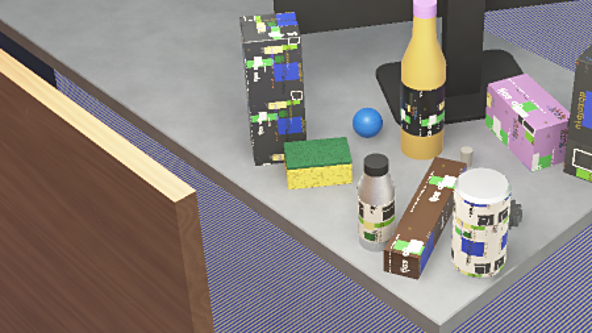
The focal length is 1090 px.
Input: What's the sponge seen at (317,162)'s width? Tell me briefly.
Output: For the sponge seen at (317,162), the width is 8 cm.
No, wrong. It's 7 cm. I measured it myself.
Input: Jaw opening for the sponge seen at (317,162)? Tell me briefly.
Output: For the sponge seen at (317,162), the width is 7 cm.
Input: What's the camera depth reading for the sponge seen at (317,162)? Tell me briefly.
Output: The range from the camera to the sponge seen at (317,162) is 118 cm.
